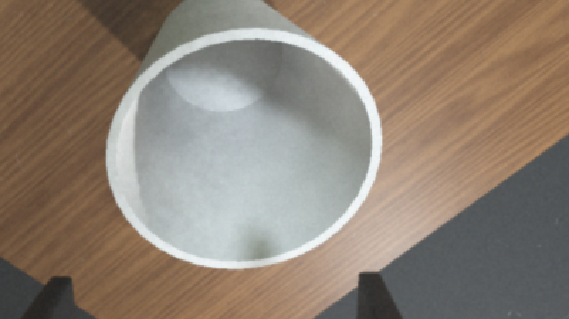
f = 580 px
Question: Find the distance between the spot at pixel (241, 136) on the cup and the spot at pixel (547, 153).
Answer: 18.2 centimeters

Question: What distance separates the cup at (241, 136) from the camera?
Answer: 26.1 centimeters

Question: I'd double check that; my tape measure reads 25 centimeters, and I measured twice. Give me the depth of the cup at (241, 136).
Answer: 25 centimeters

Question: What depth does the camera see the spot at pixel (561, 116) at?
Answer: 30.6 centimeters

